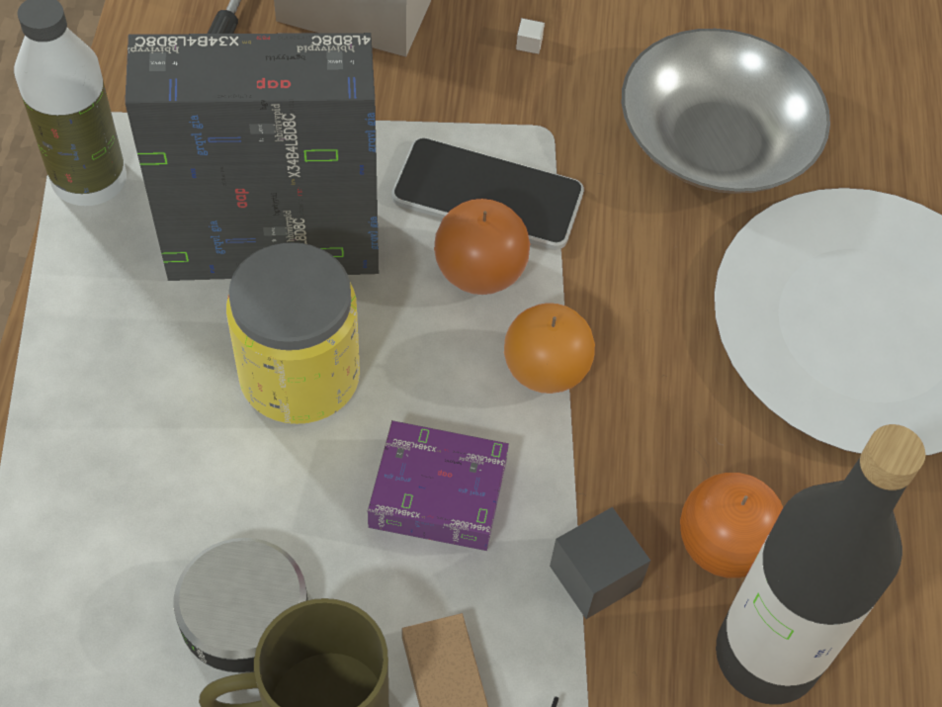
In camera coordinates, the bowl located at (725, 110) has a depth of 1247 millimetres.
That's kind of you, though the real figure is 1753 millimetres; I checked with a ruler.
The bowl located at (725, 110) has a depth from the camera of 1753 millimetres.
